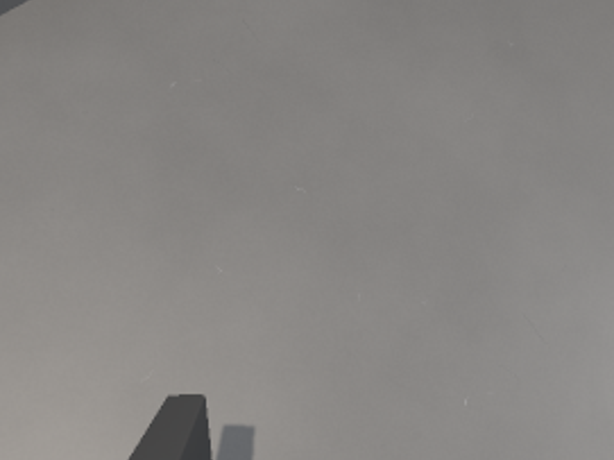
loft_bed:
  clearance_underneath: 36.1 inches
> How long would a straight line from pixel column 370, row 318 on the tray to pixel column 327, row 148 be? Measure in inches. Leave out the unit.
1.8
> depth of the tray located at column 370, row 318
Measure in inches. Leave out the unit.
7.1
